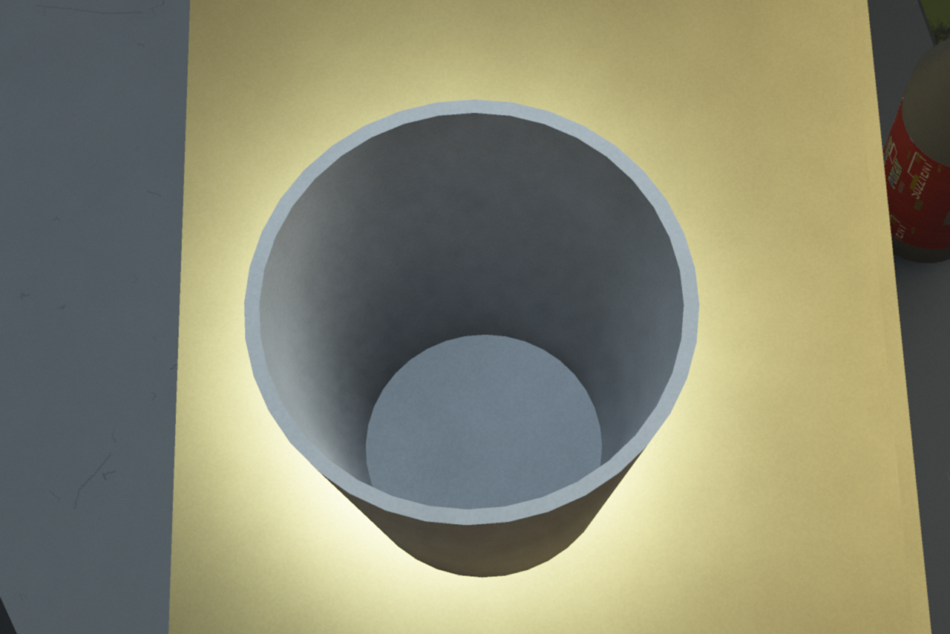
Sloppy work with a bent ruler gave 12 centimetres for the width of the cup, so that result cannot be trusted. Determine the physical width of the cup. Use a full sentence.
Measured across, the cup comes to 9 centimetres.
